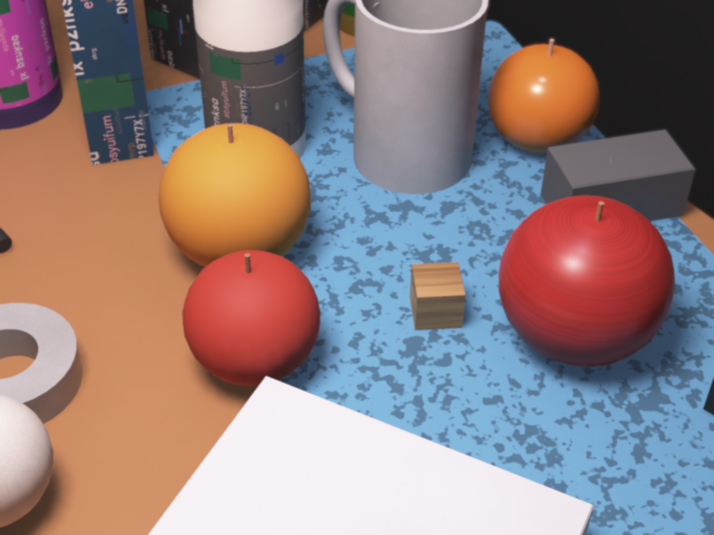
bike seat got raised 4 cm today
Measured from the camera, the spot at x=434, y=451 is 49 cm away.
